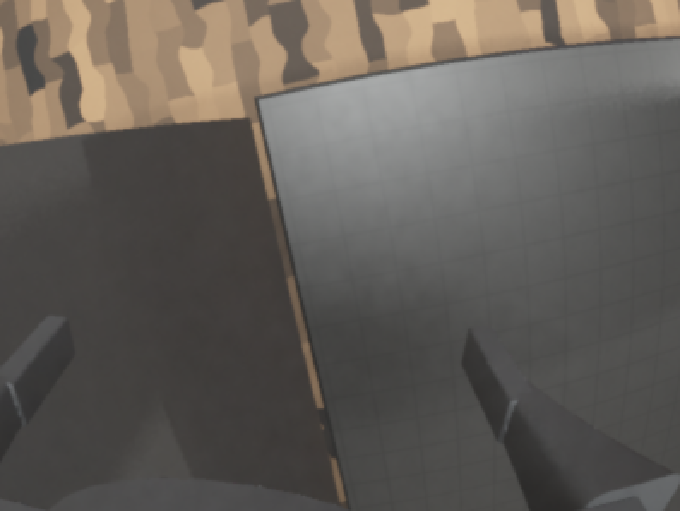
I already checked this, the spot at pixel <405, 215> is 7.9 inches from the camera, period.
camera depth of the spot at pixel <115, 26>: 29.6 inches
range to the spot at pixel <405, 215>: 7.9 inches
